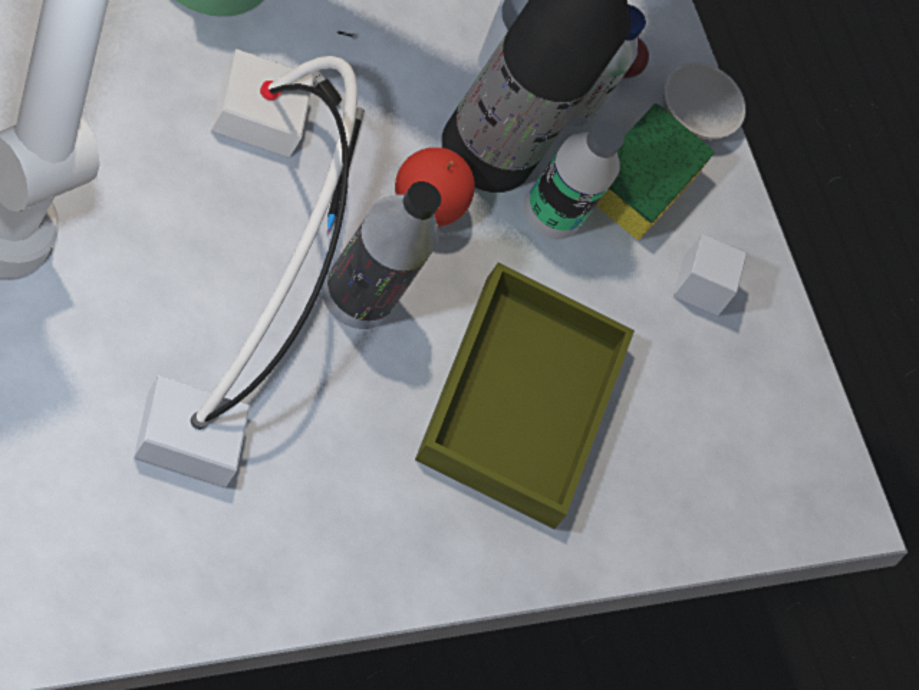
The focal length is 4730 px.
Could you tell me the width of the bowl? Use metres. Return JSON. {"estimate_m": 0.08}
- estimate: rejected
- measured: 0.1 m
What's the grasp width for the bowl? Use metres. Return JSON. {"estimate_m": 0.1}
